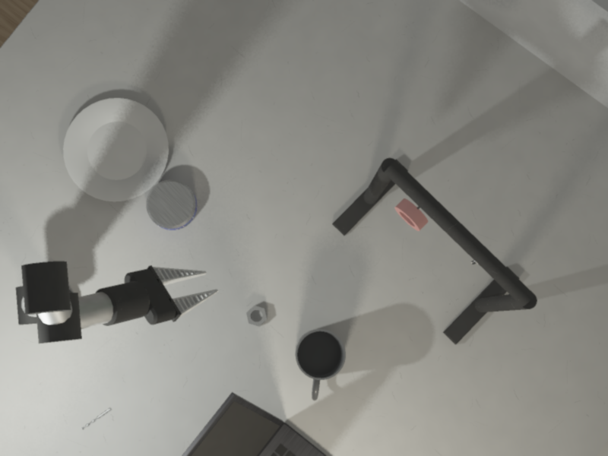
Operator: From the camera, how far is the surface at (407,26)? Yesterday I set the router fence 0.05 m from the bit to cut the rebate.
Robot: 1.71 m
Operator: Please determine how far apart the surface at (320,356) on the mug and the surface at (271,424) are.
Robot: 0.14 m
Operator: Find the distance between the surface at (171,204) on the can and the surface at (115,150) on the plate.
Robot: 0.15 m
